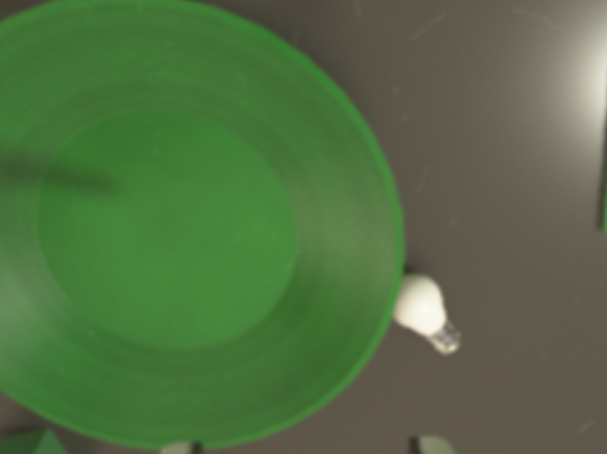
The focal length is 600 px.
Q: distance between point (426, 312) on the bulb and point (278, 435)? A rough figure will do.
10 cm
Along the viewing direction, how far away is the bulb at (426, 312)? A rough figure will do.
22 cm
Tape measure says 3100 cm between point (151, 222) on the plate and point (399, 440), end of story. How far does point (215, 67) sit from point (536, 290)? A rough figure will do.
15 cm
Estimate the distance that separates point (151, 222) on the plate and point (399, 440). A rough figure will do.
3100 cm can't be right. It looks like about 15 cm.
